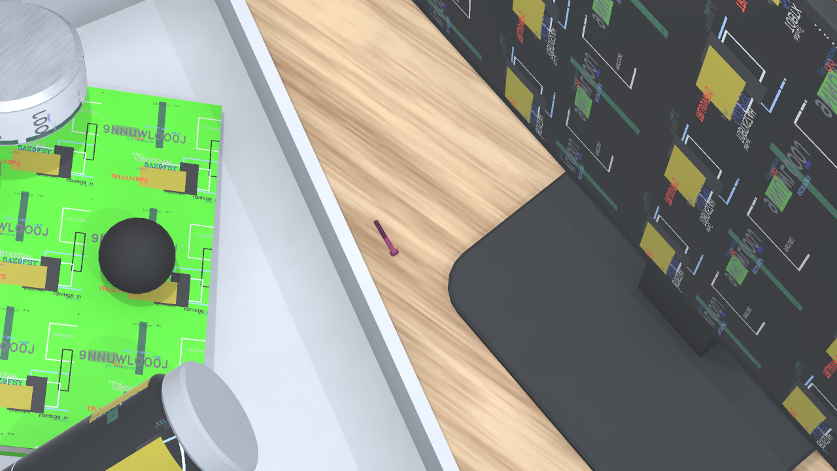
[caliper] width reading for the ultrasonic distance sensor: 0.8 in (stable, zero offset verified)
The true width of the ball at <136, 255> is 1.6 in.
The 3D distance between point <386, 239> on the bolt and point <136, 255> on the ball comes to 6.5 in.
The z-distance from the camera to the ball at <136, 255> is 39 in.
